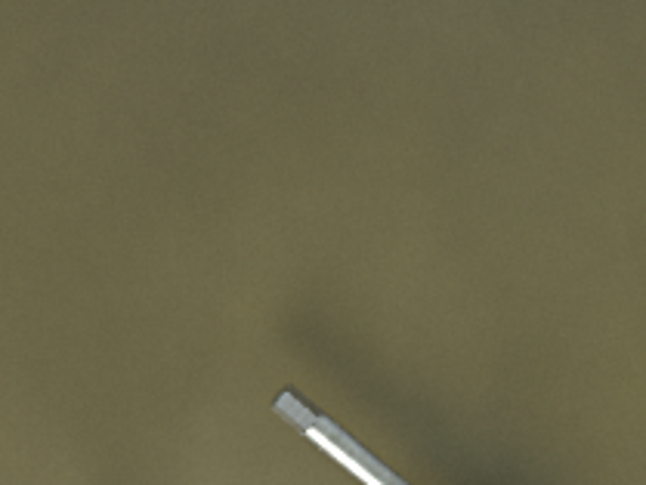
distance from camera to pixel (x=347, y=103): 142 mm.
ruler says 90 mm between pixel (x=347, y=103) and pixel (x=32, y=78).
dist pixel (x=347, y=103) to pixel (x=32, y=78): 90 mm.
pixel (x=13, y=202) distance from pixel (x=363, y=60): 106 mm.
